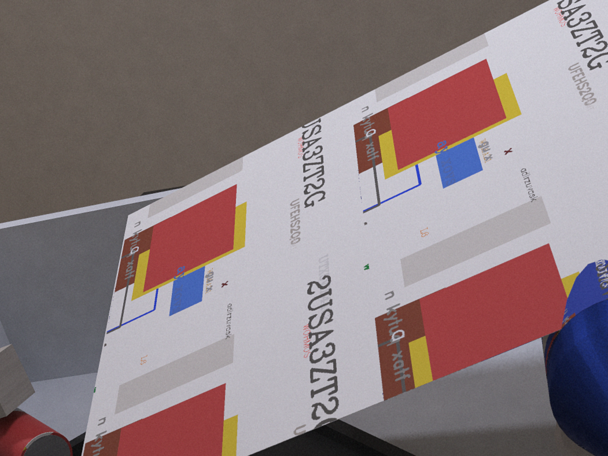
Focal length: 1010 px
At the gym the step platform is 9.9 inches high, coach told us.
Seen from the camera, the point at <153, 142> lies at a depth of 126.1 inches.
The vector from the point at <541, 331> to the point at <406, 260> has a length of 3.1 inches.
